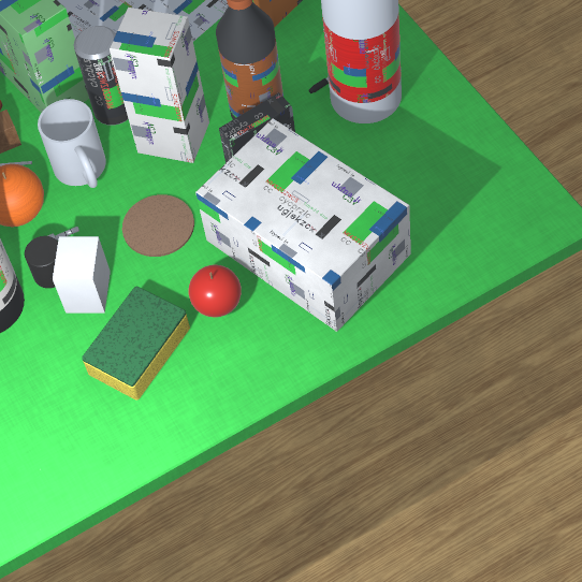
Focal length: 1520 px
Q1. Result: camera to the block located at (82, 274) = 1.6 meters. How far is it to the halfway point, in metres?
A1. 0.8 meters

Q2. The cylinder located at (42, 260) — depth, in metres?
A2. 1.64 meters

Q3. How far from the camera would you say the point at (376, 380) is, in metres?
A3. 2.31 meters

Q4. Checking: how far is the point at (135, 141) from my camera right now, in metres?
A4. 1.75 meters

